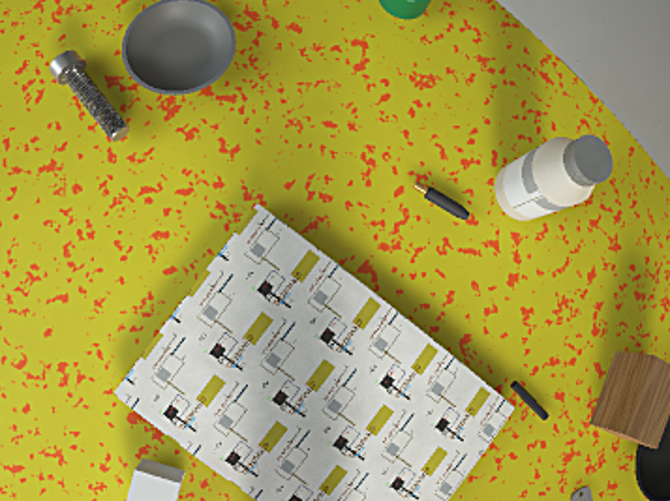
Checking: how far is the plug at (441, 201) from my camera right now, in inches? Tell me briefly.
Roughly 15.4 inches.

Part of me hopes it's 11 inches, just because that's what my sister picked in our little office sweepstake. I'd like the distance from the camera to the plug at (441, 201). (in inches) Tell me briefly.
Estimated at 15.4 inches.

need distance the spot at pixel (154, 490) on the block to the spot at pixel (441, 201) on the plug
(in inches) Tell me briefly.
approx 10.8 inches

